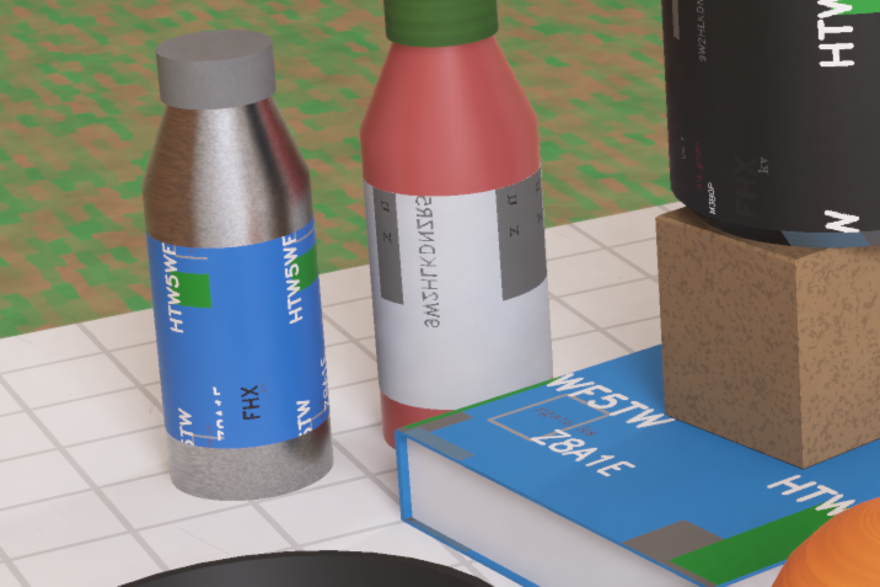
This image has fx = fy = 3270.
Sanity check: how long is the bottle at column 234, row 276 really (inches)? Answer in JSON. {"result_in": 4.9}
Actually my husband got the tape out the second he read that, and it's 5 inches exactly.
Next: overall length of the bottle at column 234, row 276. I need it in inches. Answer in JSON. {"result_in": 5}
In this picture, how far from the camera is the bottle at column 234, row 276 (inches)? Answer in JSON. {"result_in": 34.2}
